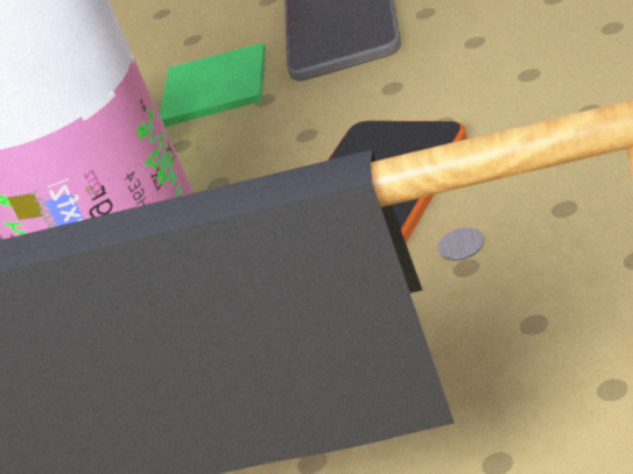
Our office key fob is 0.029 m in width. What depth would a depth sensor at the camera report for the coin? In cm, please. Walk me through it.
Actual span ≈ 2.2 cm
Endpoints: (439, 251), (483, 236)
Span in the image = sqrt((483 - 439)^2 + (251 - 236)^2) = 46 px
Focal length ≈ 1480 px
Distance from the camera = focal length * actual span / span in the image = 1480 * 2.2 / 46 = 70.8 cm
